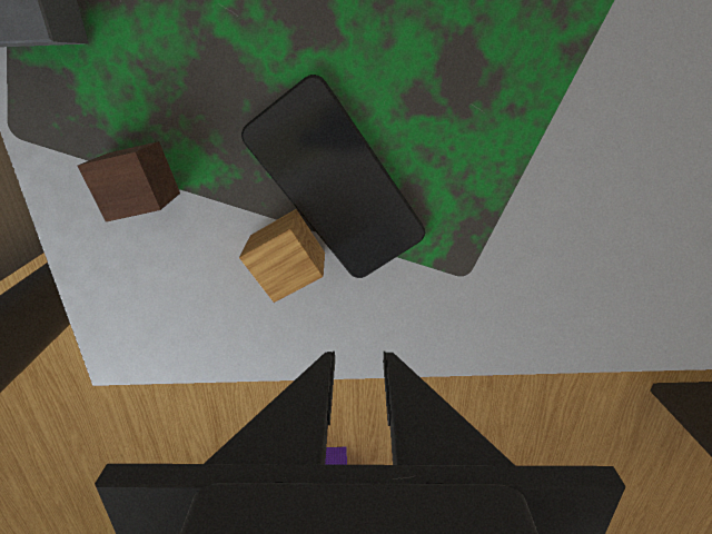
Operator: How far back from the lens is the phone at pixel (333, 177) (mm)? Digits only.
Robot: 317
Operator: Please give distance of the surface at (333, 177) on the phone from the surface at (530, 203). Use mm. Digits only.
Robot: 161
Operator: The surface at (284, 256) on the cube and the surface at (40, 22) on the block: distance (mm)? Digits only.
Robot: 195
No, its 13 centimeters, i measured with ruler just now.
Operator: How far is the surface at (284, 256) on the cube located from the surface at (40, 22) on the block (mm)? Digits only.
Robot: 130
